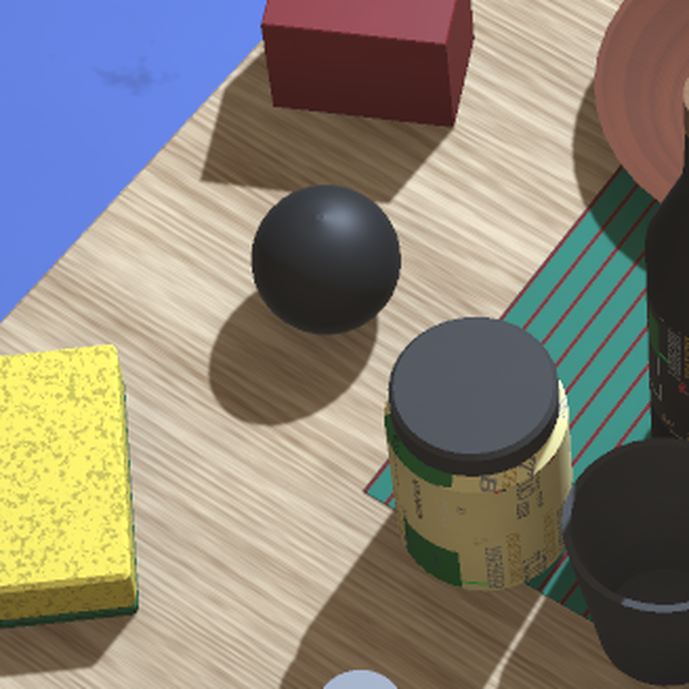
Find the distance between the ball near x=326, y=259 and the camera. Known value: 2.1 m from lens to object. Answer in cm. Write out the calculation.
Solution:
Depth ~ 210.0 cm, as given
No estimate is needed, so the answer is 210.0 cm.
